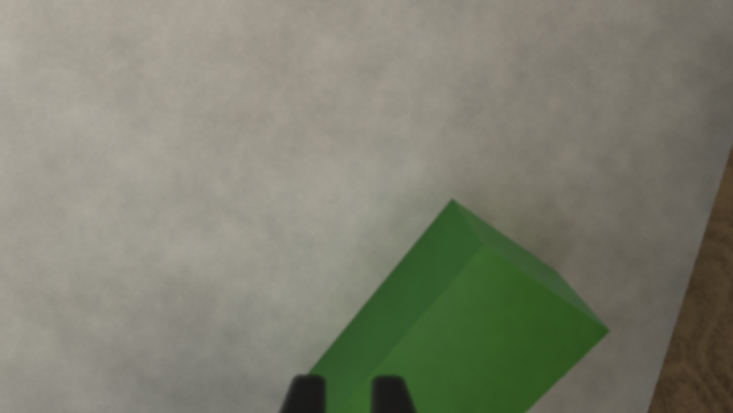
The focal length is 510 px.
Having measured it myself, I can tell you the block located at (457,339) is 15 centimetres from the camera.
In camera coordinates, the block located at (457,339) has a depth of 15 centimetres.
